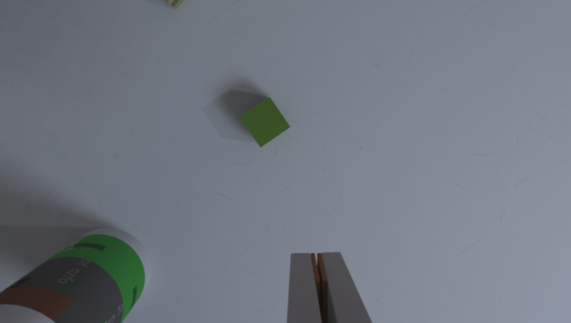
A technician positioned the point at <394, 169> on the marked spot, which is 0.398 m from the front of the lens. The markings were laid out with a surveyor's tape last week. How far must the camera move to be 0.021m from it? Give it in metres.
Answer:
0.377m
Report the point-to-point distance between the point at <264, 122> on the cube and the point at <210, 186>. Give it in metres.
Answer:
Approximately 0.094m
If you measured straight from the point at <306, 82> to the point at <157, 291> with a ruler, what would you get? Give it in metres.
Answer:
Approximately 0.268m
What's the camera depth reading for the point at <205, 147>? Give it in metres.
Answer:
Approximately 0.39m
